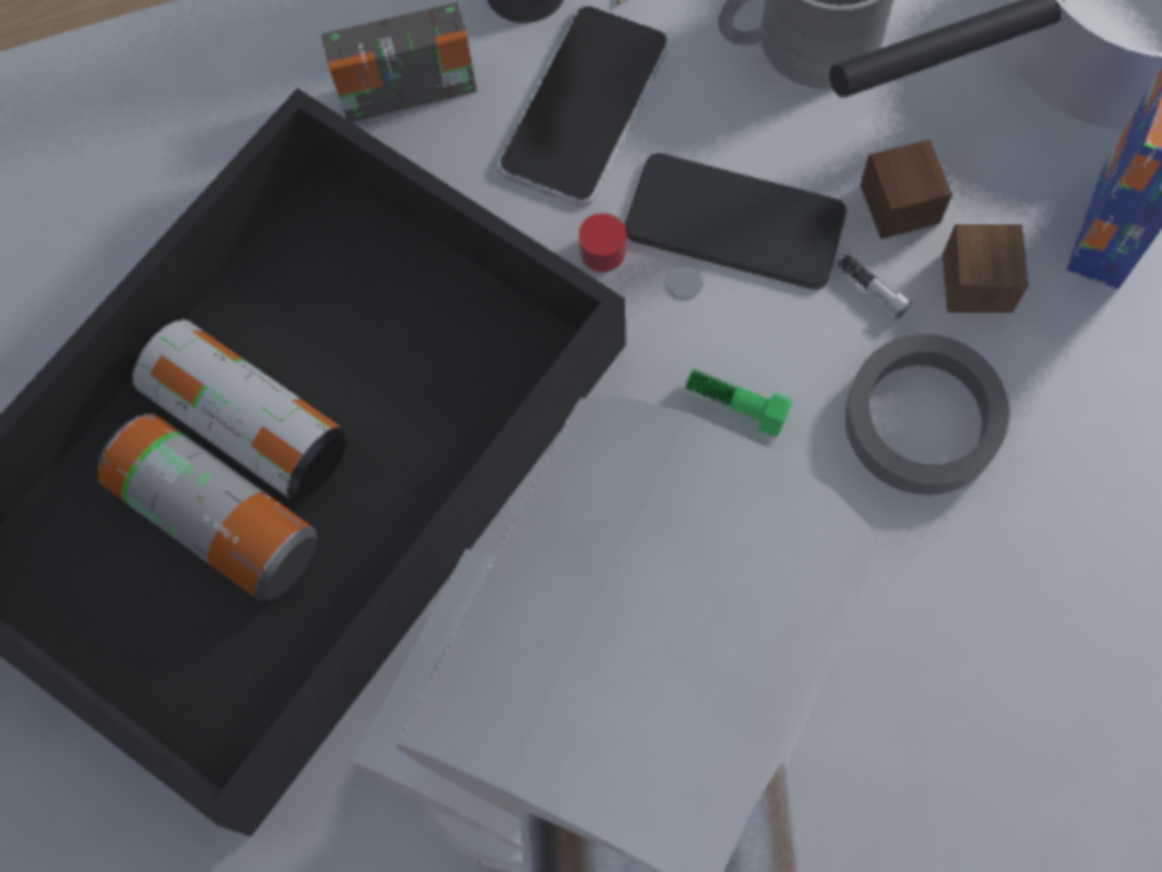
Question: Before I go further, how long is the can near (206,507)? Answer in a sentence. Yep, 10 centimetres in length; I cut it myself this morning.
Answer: It's 10 centimetres long.

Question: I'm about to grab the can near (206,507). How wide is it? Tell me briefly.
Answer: 3.7 centimetres wide.

